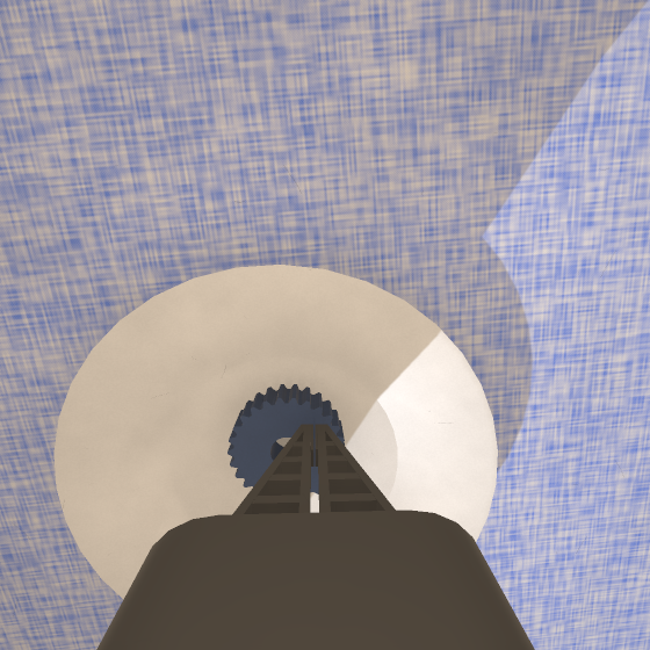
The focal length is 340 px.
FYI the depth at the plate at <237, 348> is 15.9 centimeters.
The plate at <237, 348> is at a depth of 15.9 centimeters.
